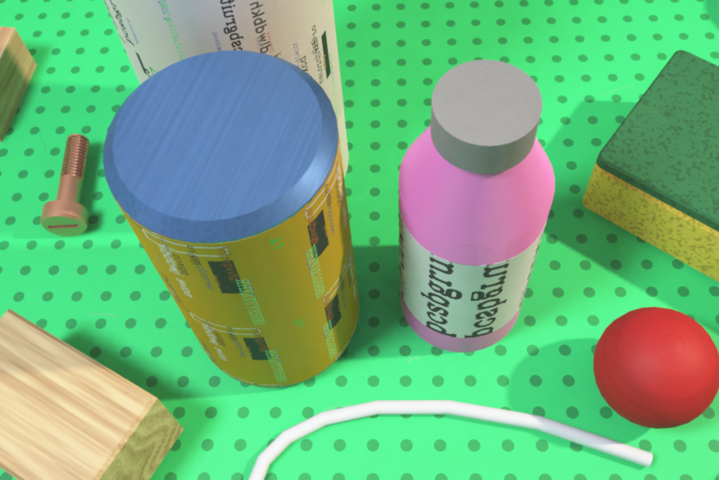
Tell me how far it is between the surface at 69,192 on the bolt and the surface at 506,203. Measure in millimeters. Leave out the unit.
202

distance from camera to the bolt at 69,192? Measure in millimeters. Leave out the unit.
343

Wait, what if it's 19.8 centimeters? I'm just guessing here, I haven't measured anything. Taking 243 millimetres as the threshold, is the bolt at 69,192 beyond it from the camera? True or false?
true

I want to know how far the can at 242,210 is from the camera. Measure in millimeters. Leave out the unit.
206

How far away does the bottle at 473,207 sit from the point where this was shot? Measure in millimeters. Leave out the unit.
230

